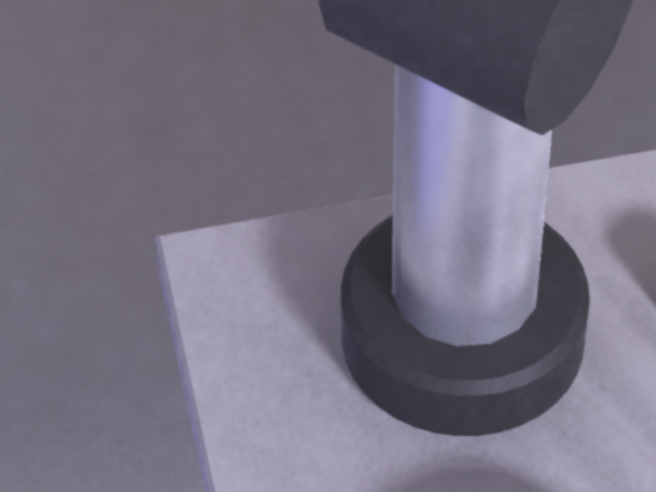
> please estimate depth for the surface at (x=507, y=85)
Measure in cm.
Its depth is about 74.3 centimetres.
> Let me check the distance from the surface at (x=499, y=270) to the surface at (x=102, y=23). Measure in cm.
About 120.1 centimetres, straight-line.
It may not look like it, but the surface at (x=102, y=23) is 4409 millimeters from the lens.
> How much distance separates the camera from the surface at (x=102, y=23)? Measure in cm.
From what you told me, 440.9 centimetres.
